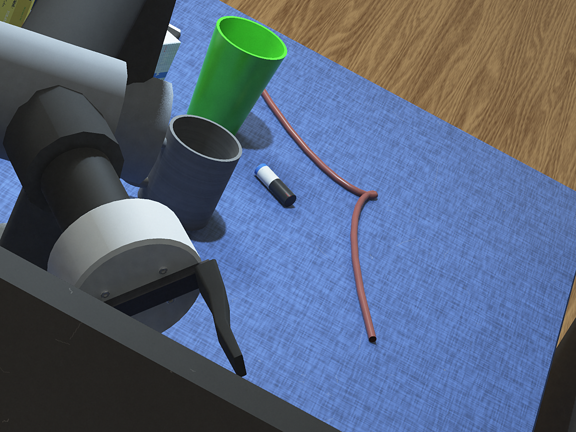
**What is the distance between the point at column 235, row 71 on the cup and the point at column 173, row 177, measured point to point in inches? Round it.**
7

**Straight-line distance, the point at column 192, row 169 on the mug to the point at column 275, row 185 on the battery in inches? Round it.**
6

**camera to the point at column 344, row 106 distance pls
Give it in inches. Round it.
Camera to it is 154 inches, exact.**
154

